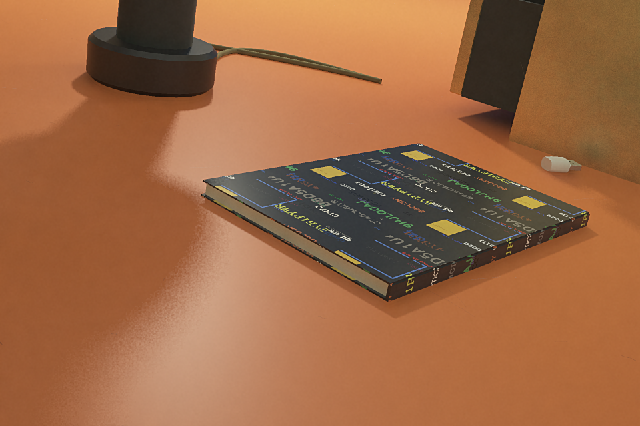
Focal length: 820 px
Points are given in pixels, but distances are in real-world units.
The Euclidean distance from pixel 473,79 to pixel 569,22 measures 5 inches.
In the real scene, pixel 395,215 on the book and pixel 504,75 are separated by 13 inches, point to point.
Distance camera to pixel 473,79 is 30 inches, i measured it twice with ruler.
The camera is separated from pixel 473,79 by 30 inches.
